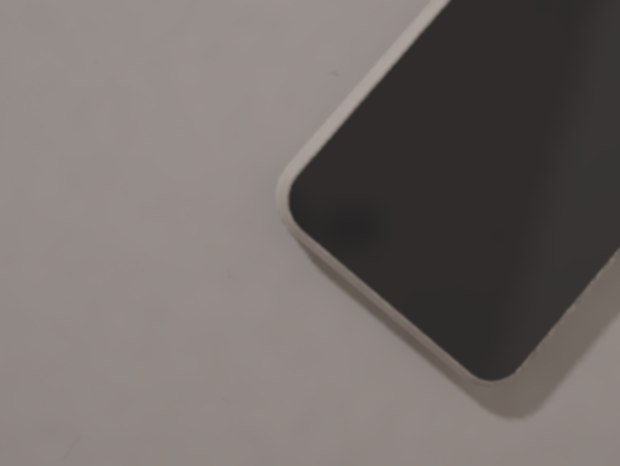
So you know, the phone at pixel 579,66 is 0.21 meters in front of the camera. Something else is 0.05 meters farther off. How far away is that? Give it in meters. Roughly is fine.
0.26 meters
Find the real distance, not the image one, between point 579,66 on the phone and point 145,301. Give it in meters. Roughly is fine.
about 0.11 meters
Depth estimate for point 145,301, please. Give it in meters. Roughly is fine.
about 0.21 meters
